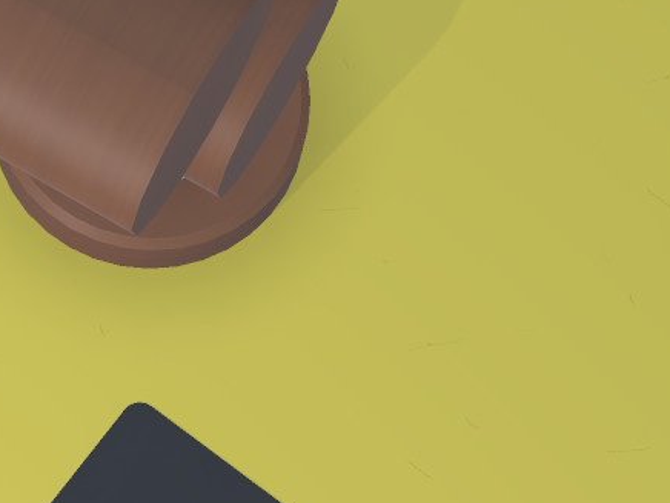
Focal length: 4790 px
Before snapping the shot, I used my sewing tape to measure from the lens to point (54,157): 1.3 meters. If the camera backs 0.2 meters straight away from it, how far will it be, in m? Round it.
1.5
